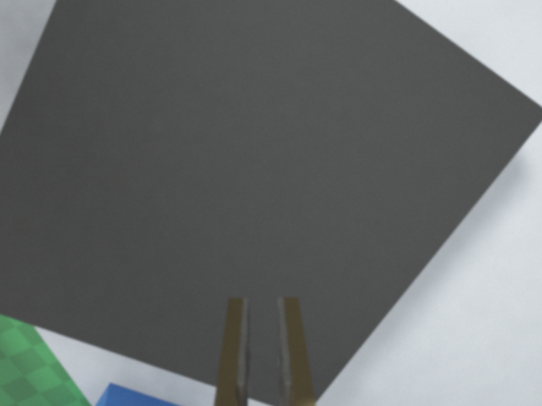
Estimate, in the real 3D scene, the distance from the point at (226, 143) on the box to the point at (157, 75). 3.2 cm
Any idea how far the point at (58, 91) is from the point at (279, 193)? 8.2 cm
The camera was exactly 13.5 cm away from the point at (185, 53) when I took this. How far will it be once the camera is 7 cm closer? 6.5 cm
